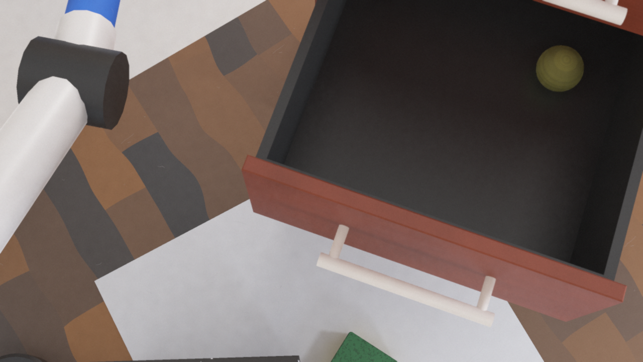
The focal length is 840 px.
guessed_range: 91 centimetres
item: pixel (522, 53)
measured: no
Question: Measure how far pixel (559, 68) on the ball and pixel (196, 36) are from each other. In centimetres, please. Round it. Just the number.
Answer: 118

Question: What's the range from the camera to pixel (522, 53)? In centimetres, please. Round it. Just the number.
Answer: 75

